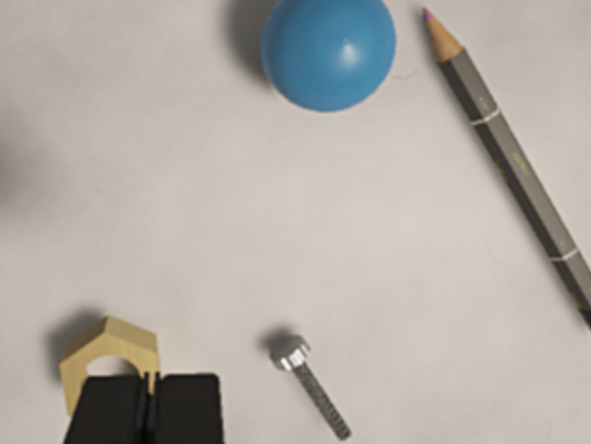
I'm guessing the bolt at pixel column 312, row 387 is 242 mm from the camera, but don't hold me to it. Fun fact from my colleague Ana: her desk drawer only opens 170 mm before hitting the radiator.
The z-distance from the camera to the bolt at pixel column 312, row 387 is 231 mm.
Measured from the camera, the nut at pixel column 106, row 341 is 204 mm away.
